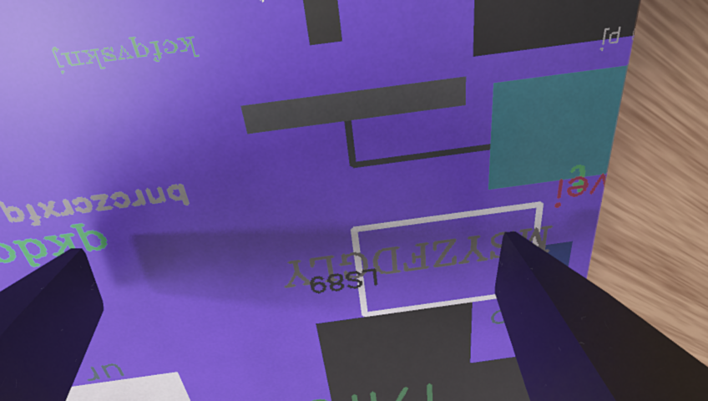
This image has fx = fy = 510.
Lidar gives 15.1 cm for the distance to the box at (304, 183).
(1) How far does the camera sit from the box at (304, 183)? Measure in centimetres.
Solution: 15.1 cm
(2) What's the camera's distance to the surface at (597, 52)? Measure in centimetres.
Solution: 13.7 cm
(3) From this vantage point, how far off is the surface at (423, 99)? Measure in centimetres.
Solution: 14 cm
